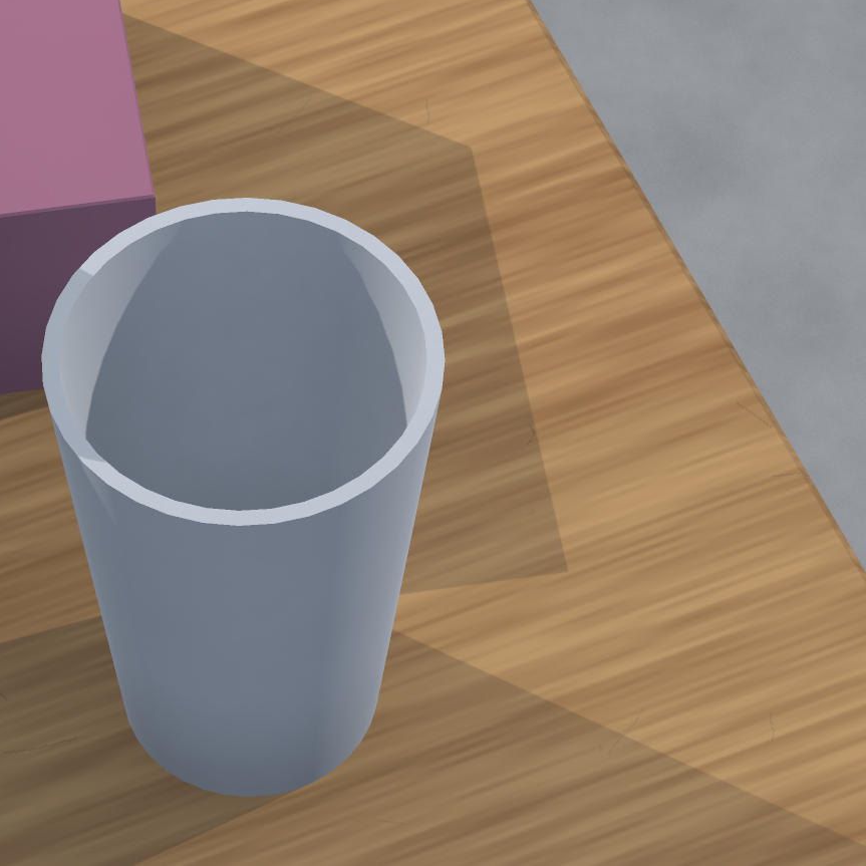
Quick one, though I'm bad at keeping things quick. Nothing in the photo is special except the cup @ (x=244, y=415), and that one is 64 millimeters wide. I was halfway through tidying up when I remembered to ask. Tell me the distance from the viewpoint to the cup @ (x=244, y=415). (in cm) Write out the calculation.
Actual size = 6.4 cm (from the question)
Edges: (81, 537), (429, 450)
Size in pixels = √((429 - 81)² + (537 - 450)²) = 359 px
Focal length ≈ 4850 px
Depth = focal length × actual size / size in pixels = 4850 × 6.4 / 359 = 86.5 cm
